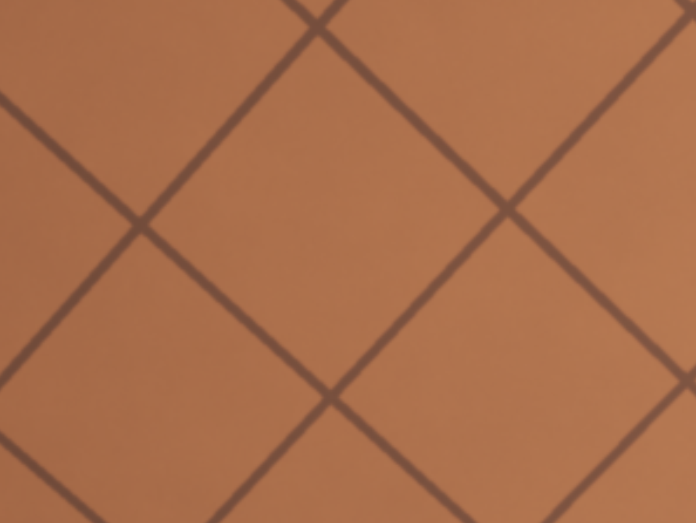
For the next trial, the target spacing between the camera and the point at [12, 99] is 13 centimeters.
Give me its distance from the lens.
Estimated at 23.2 centimeters.

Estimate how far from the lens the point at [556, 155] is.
Maybe 24.3 centimeters.

